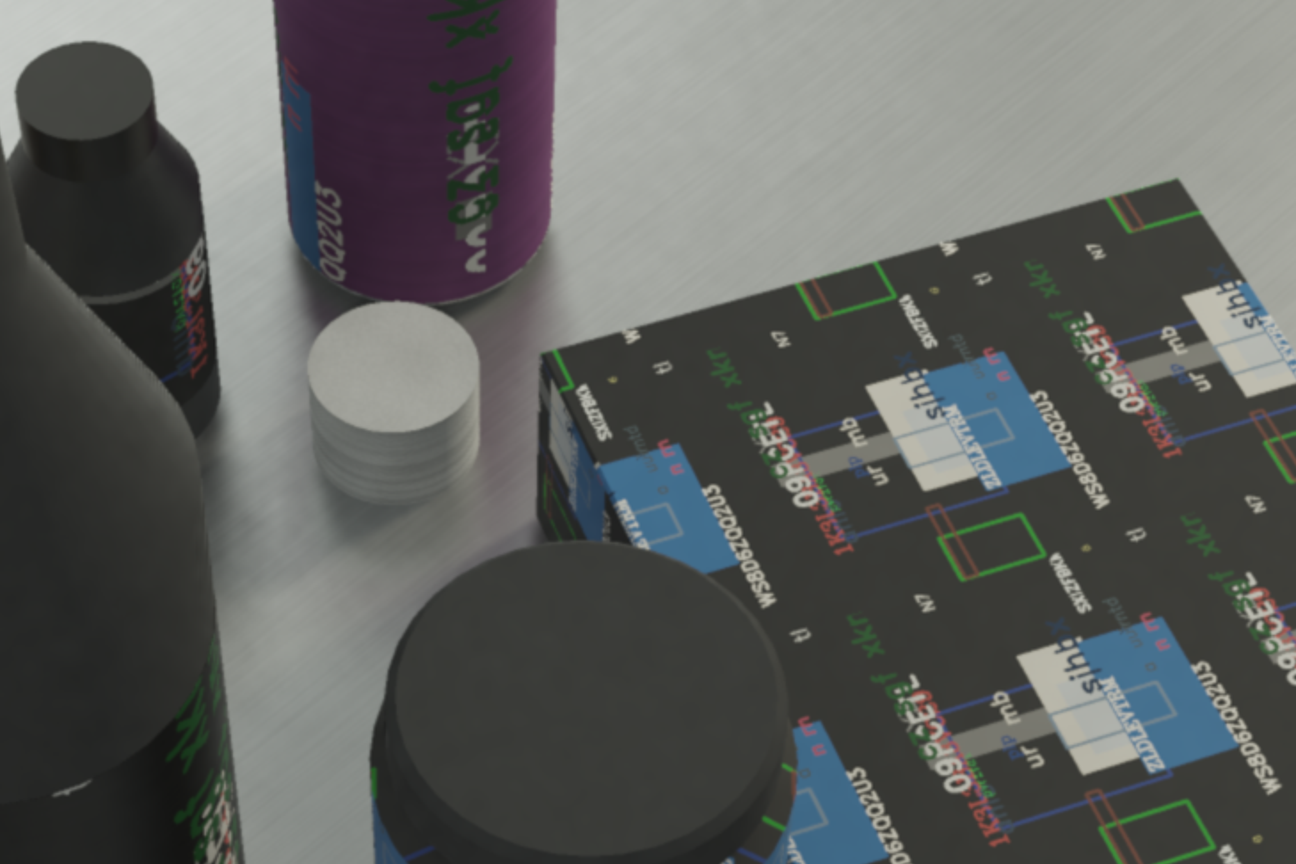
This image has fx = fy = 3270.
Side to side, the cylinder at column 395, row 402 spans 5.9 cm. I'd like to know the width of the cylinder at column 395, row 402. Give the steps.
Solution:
True size ~ 5.9 cm (from the question)
Answer: 5.9 cm
